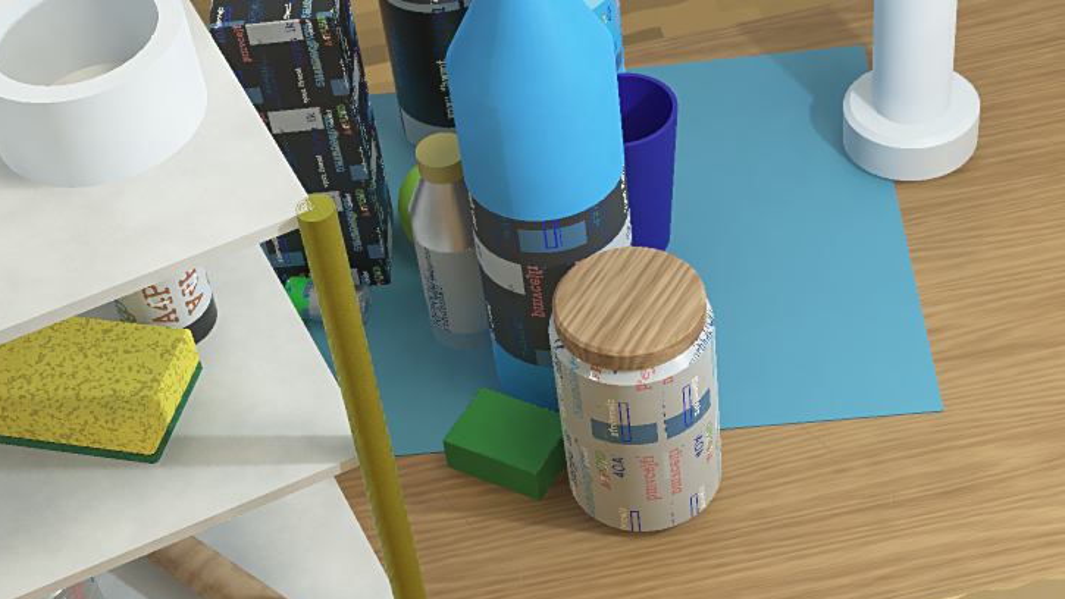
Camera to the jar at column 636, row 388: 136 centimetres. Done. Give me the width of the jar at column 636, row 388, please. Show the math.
Depth ≈ 136.0 cm (given)
Endpoints: (559, 399), (716, 378)
Span in the image = √((716 - 559)² + (399 - 378)²) = 158 px
Focal length ≈ 2010 px
True span = depth · span in the image / focal length = 136.0 · 158 / 2010 = 10.7 cm
